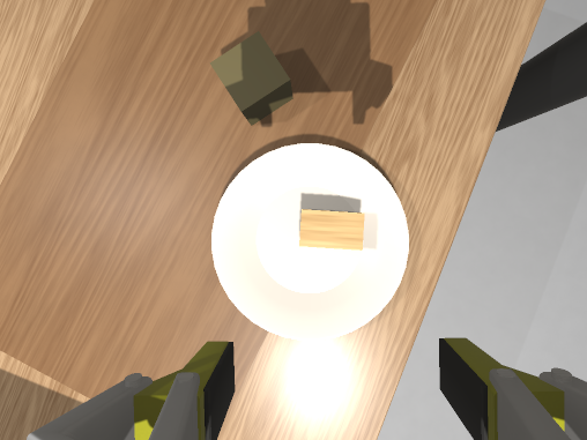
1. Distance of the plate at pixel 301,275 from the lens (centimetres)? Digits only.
35.6
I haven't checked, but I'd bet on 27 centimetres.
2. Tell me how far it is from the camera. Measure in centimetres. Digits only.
35.6
